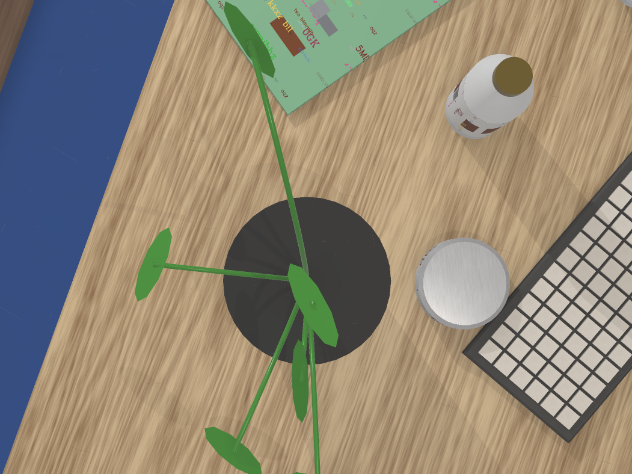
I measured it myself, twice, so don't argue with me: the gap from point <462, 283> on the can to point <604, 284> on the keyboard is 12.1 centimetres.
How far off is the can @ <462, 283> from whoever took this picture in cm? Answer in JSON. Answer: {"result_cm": 90.5}
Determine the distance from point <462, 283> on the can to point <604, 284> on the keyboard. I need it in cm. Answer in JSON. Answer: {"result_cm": 12.1}
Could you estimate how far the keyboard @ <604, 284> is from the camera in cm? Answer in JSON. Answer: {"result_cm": 92.5}
